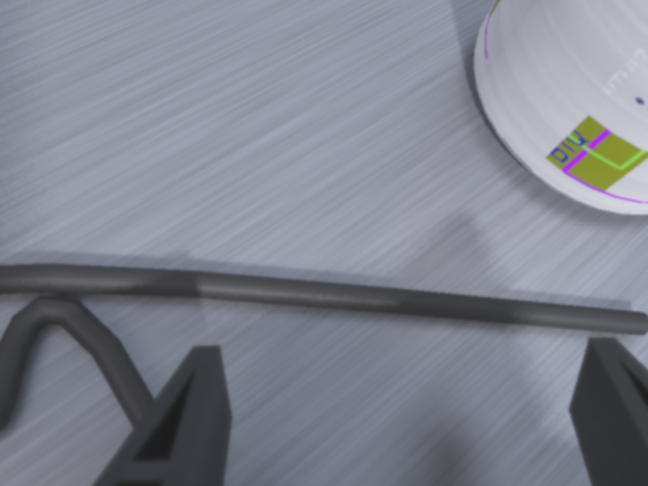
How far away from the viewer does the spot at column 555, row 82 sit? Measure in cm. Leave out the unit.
13.6

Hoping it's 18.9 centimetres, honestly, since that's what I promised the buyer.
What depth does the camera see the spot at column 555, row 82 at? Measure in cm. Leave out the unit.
13.6

